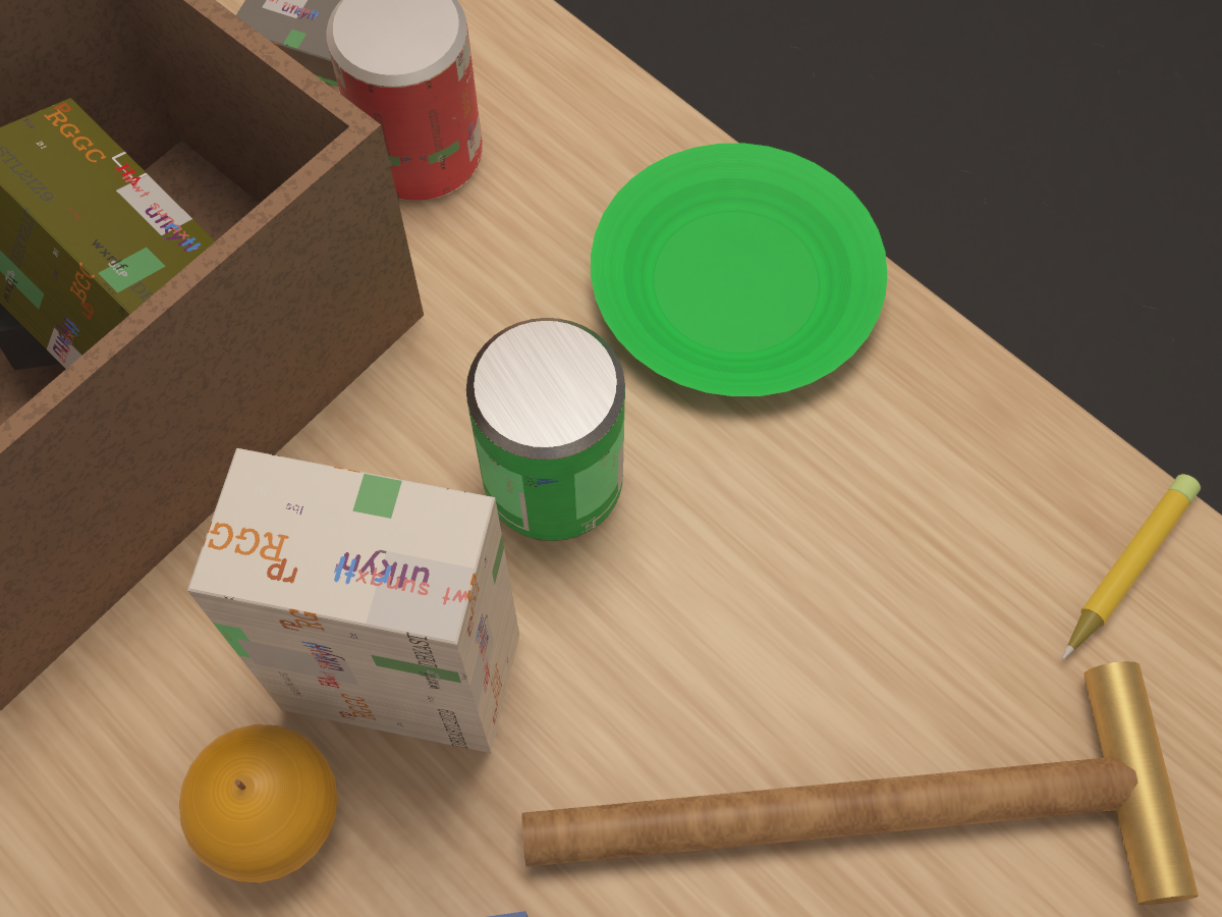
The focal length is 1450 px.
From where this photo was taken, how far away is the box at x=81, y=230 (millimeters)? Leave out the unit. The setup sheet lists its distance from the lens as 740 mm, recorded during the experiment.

740

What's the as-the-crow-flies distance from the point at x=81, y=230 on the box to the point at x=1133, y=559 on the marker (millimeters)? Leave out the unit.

598

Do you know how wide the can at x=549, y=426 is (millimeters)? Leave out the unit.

78

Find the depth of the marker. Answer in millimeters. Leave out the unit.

817

